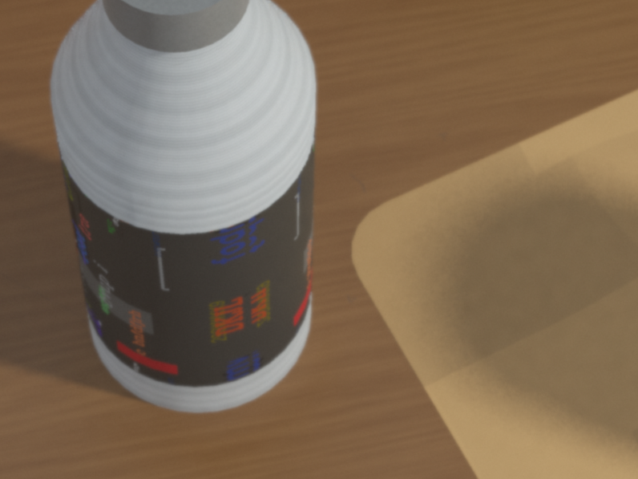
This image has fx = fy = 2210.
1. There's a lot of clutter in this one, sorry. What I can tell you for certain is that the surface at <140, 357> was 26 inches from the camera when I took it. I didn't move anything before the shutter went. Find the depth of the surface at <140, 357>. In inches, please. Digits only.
26
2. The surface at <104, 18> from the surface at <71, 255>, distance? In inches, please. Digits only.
7
